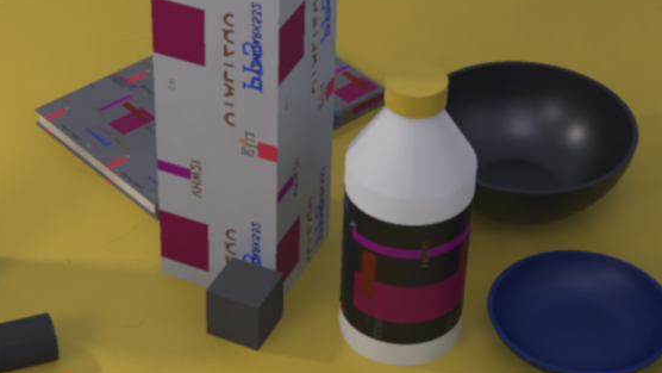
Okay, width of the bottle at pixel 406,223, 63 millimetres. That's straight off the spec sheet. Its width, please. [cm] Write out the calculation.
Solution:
True span ≈ 6.3 cm (from the question)
Answer: 6.3 cm
